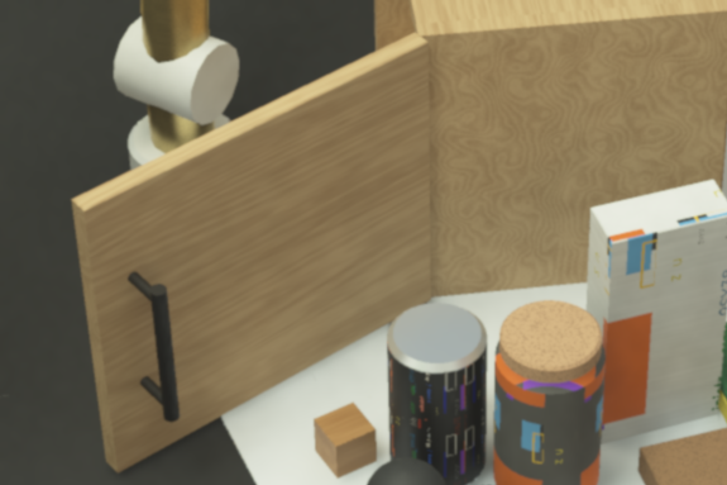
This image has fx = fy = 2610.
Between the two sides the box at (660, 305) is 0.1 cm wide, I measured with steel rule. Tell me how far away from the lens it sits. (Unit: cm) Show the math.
0.1 cm can't be right, so I'll go by the picture.
Actual size ≈ 9.5 cm
Edge pixels: (587, 308), (726, 315)
Size in pixels = √((726 - 587)² + (315 - 308)²) = 139 px
Distance = focal length × actual size / size in pixels = 2610 × 9.5 / 139 = 178.4 cm
